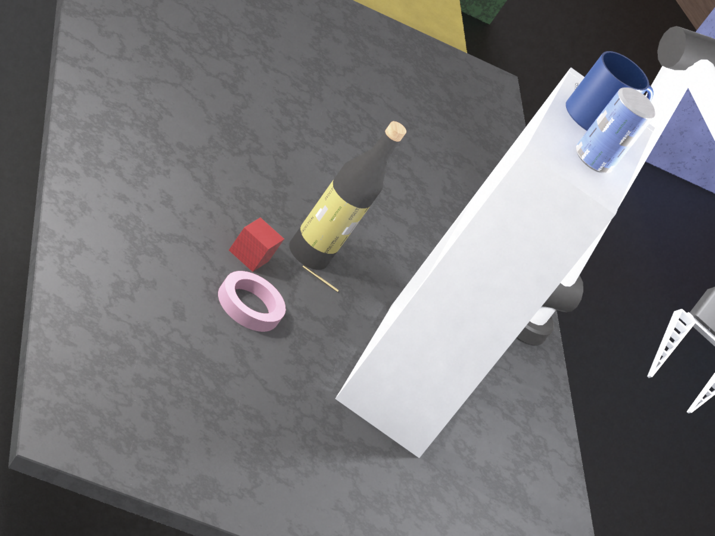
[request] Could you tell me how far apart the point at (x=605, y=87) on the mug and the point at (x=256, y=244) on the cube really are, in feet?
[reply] approximately 2.2 ft
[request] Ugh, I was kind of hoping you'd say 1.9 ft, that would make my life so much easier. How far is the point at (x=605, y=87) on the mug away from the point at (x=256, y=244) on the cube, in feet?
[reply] approximately 2.2 ft
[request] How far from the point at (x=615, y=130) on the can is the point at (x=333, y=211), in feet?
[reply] approximately 2 ft
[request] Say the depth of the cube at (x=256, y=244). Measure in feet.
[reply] approximately 12.5 ft
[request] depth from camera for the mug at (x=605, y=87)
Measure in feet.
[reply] approximately 11.5 ft
